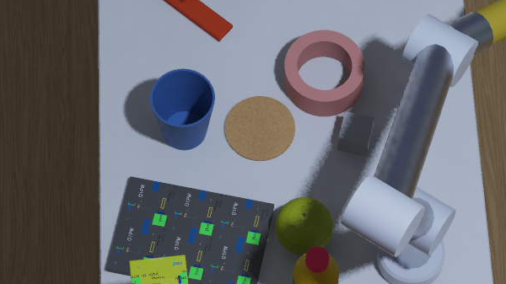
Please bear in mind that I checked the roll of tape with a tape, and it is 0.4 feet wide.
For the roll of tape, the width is 0.4 feet.
